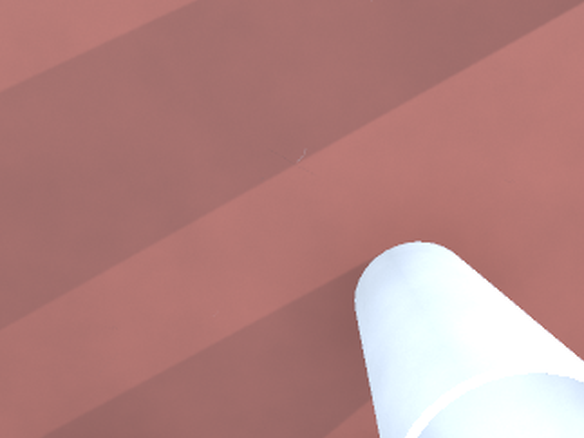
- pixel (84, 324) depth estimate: 29.3 cm
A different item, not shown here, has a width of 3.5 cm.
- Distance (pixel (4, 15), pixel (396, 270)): 16.7 cm
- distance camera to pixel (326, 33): 26.3 cm
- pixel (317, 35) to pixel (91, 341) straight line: 15.1 cm
